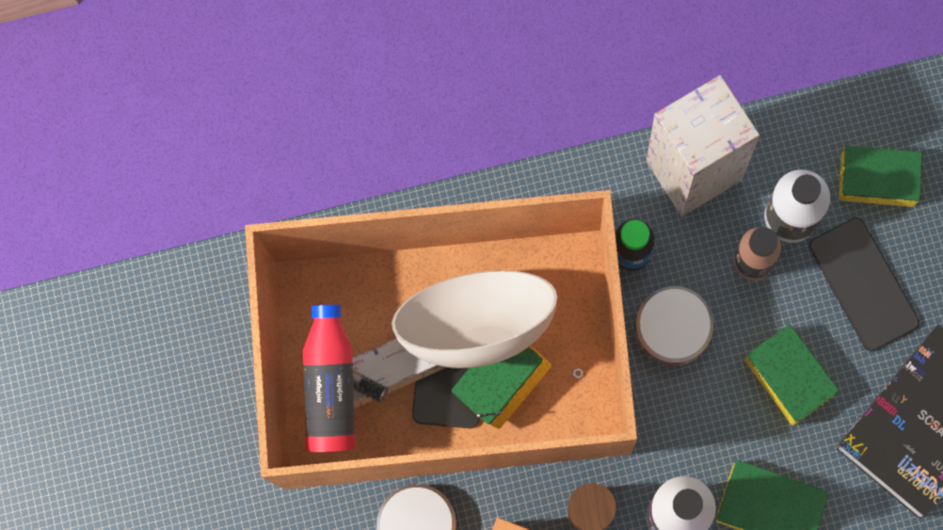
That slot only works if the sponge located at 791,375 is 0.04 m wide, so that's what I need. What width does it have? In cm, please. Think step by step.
Depth ≈ 209.6 cm
Edge pixels: (768, 391), (814, 357)
Apparent size = √((814 - 768)² + (391 - 357)²) = 57 px
Focal length ≈ 1930 px
Physical size = depth · apparent size / focal length = 209.6 · 57 / 1930 = 6.2 cm
